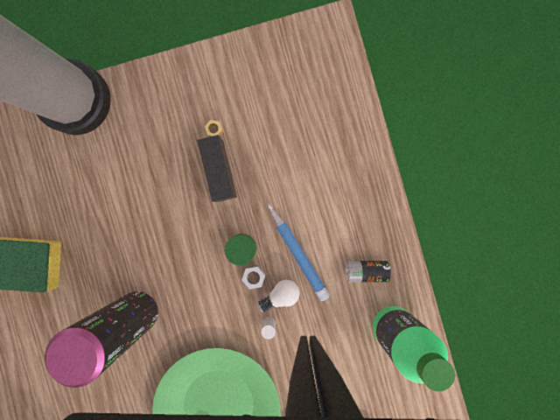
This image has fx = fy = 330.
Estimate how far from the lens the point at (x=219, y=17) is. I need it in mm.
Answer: Approximately 1203 millimeters
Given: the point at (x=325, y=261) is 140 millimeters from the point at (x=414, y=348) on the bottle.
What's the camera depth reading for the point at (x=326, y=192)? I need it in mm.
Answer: Approximately 415 millimeters
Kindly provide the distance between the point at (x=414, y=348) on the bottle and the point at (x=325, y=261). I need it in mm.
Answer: 140 millimeters
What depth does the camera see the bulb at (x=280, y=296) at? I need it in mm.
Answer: Approximately 387 millimeters
